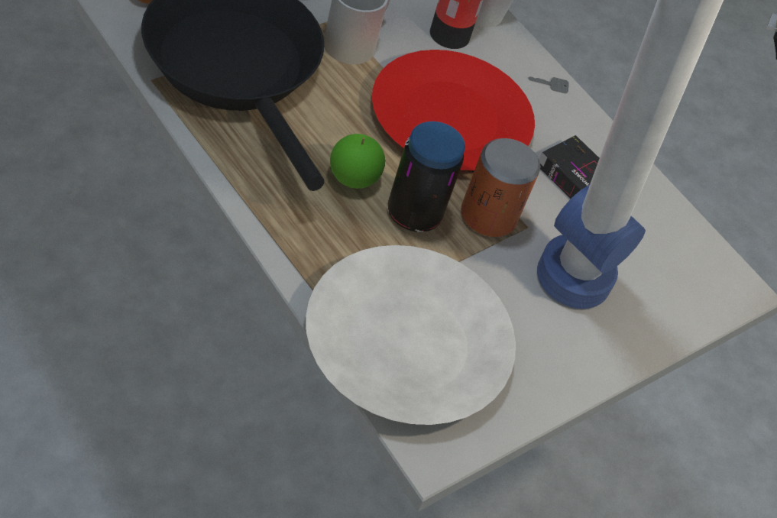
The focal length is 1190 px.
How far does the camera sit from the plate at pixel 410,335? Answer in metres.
1.37 meters from the camera.

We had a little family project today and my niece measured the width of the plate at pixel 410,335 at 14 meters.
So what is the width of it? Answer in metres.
I think there's been a mix-up: it looks like 0.24 meters, not 14 meters.

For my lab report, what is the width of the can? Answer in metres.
roughly 0.07 meters

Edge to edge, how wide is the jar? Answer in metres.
About 0.07 meters across.

